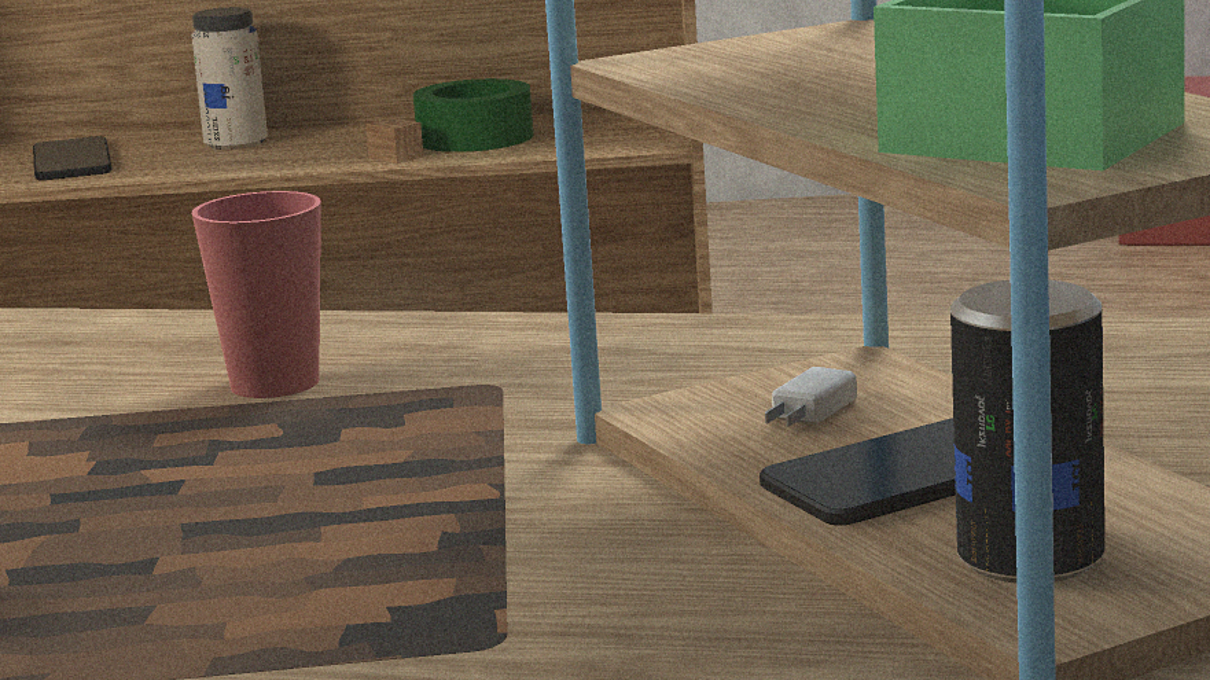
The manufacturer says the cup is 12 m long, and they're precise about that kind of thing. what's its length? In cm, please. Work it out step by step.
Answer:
12 m can't be right, so I'll go by the picture.
Distance from the camera ≈ 140.7 cm
Opposite edges: (256, 193), (256, 397)
Size in the image = 397 - 193 = 204 px
Focal length ≈ 2390 px
True size = distance from the camera × size in the image / focal length = 140.7 × 204 / 2390 = 12.0 cm
